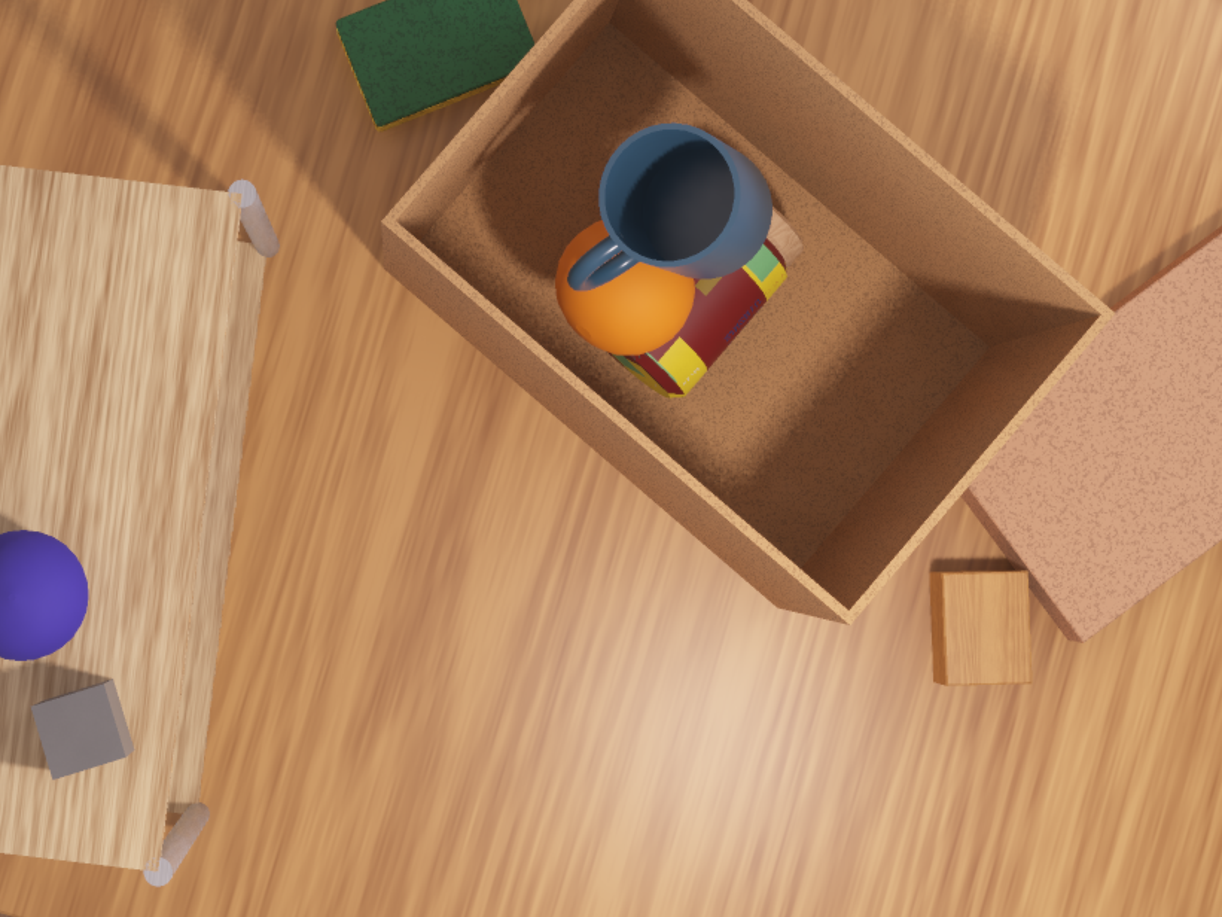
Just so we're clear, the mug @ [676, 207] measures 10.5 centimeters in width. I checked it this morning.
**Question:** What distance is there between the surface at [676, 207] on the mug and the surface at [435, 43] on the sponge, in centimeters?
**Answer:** It comes to 25.6cm.

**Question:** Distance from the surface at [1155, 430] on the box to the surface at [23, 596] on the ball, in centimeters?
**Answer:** Straight line: 80.3cm.

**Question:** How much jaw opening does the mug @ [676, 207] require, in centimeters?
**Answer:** 10.5cm wide.

